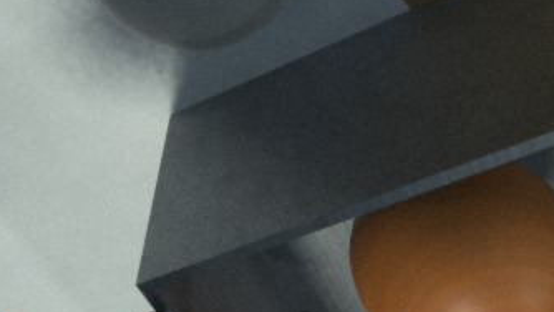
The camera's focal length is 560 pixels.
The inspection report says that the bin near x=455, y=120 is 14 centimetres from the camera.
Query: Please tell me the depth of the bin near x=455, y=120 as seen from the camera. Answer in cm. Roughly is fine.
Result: 14 centimetres
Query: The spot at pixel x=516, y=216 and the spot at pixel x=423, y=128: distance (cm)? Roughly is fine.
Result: ~5 centimetres
